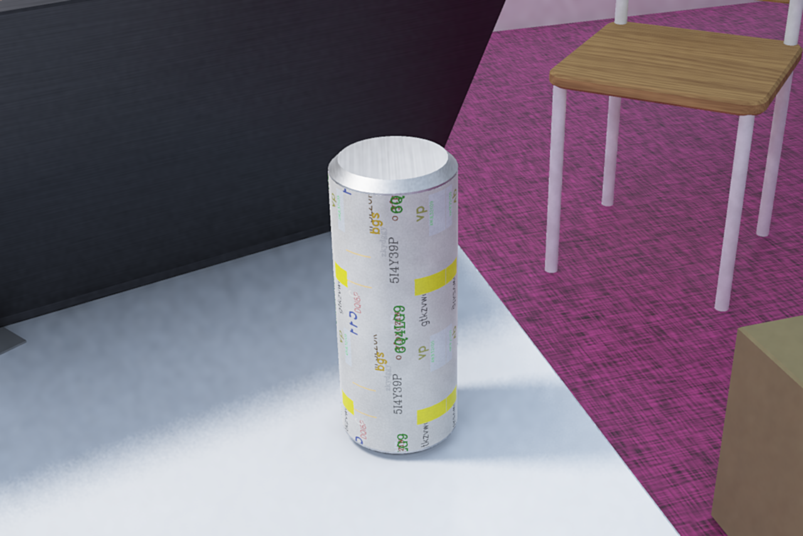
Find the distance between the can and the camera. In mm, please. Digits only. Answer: 459
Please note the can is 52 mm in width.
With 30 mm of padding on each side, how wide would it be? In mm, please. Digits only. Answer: 112
